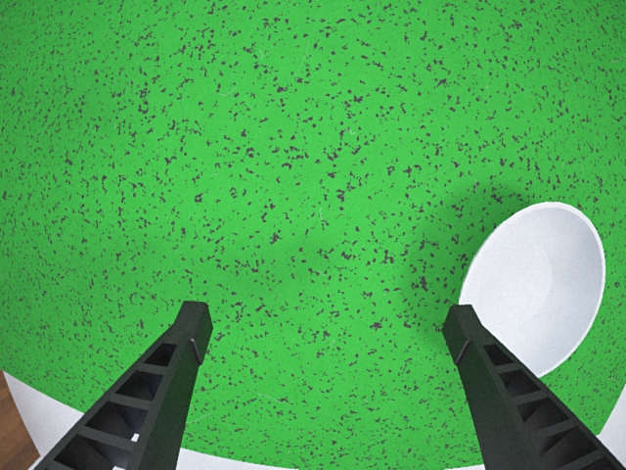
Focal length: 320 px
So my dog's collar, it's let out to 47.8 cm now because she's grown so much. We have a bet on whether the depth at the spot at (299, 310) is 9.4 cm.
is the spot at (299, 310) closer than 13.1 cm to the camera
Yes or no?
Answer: no
